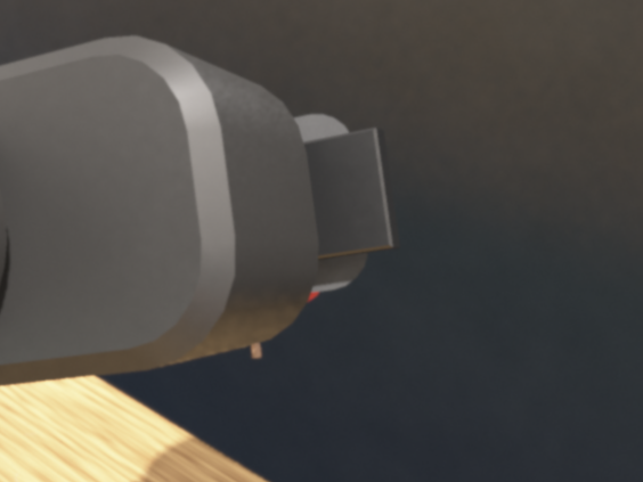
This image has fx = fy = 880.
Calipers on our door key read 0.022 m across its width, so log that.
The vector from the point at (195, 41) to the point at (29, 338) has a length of 0.557 m.
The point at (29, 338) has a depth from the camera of 0.134 m.
